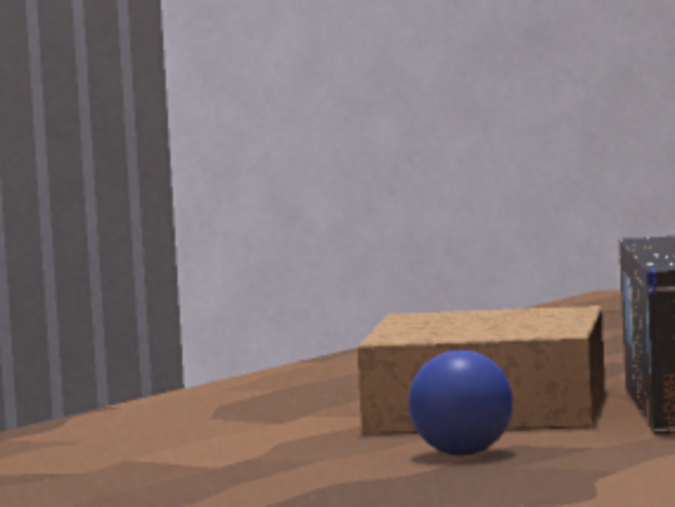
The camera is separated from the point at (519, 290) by 4.48m.
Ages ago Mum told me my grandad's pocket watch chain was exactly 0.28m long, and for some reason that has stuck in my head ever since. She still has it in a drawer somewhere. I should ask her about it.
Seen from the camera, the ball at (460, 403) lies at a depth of 1.29m.
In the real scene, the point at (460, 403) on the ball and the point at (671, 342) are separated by 0.1m, point to point.
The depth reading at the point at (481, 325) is 1.42m.
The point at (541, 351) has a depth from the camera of 1.37m.
